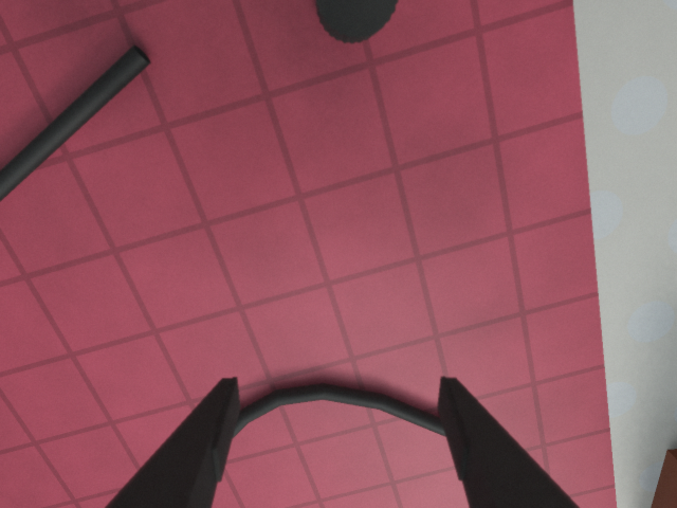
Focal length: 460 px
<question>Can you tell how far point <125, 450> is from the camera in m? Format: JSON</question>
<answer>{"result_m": 0.198}</answer>
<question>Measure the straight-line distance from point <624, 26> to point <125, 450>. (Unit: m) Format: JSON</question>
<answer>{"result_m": 0.247}</answer>
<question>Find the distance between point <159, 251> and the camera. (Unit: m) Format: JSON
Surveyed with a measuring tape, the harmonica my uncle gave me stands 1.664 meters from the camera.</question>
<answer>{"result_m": 0.167}</answer>
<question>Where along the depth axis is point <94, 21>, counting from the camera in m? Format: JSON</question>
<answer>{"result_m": 0.14}</answer>
